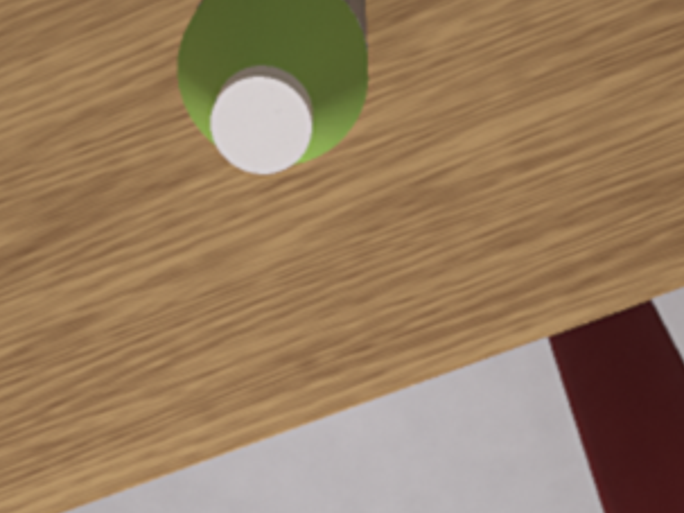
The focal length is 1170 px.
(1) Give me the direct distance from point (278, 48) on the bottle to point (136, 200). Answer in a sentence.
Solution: Measured point to point, point (278, 48) on the bottle and point (136, 200) are 0.215 meters apart.
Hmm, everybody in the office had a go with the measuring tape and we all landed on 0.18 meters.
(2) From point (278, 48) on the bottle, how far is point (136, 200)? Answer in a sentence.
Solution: The direct distance between point (278, 48) on the bottle and point (136, 200) works out to 0.18 meters.
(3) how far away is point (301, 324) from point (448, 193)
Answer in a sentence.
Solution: The straight-line distance between point (448, 193) and point (301, 324) is 0.085 meters.
